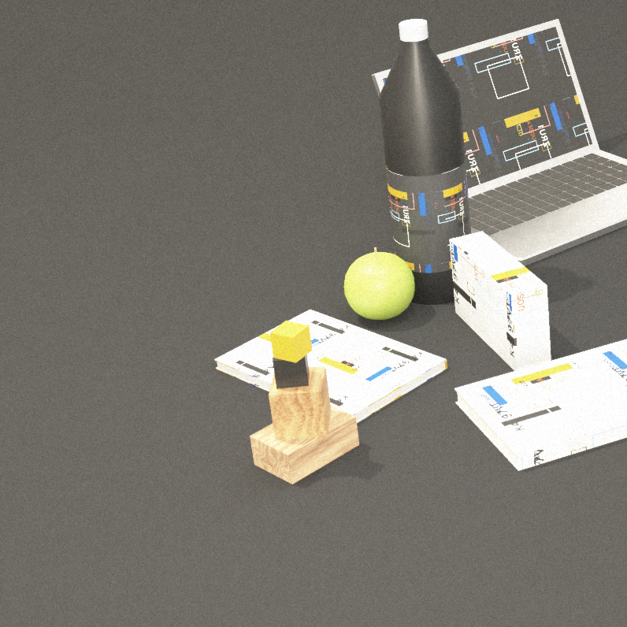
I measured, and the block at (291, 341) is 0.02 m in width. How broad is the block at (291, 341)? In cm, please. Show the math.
Real size = 2.0 cm, as given
No estimate is needed, so the answer is 2.0 cm.
